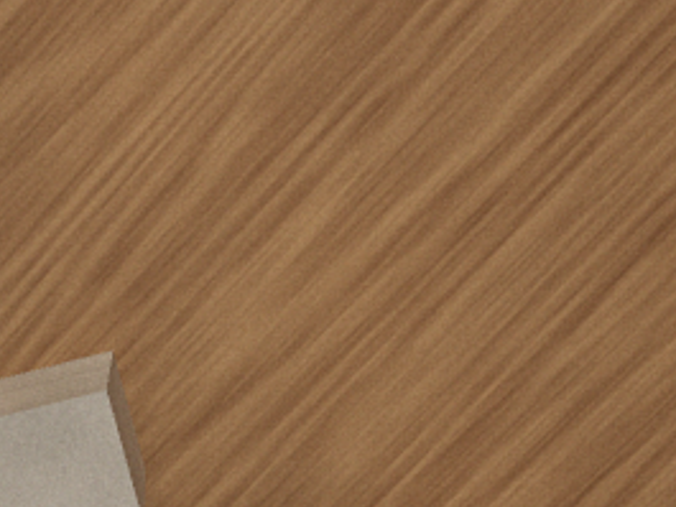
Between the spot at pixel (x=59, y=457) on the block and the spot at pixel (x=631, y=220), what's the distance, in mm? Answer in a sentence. It comes to 146mm.
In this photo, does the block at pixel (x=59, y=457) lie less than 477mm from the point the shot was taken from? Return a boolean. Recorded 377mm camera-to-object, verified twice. True
